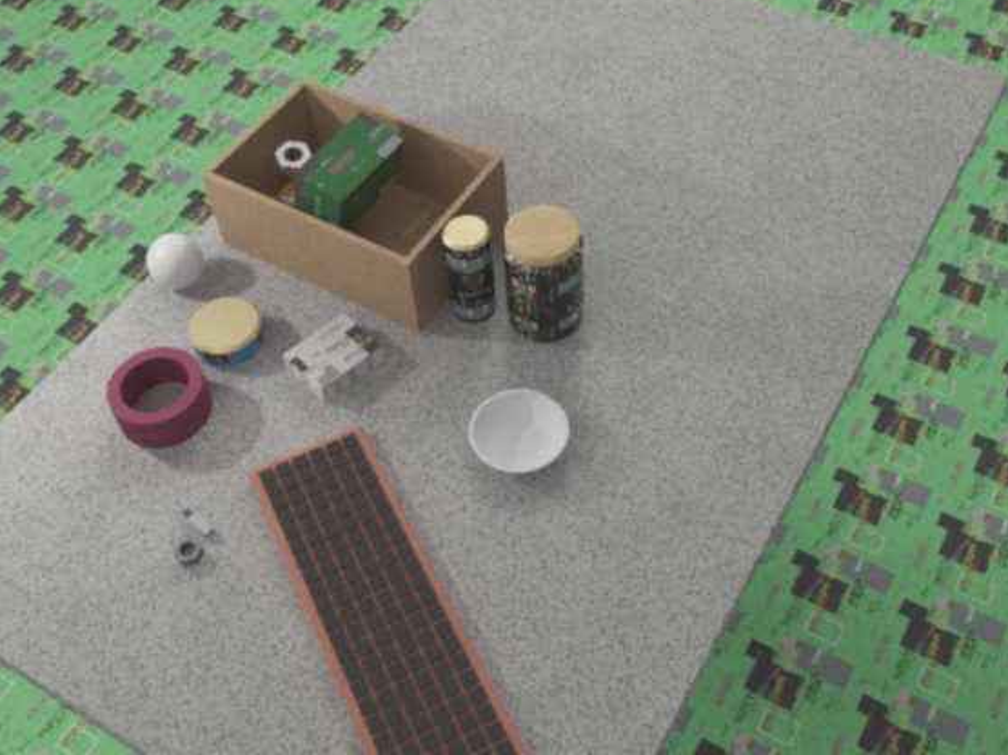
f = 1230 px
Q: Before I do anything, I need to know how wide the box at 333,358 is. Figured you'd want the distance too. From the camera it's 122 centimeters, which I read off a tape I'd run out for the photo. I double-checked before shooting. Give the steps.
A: Distance from the camera = 122.0 cm, as given
Endpoints: (301, 380), (366, 333)
Span in the image = sqrt((366 - 301)**2 + (380 - 333)**2) = 80 px
True span = distance from the camera * span in the image / focal length = 122.0 * 80 / 1230 = 7.9 cm
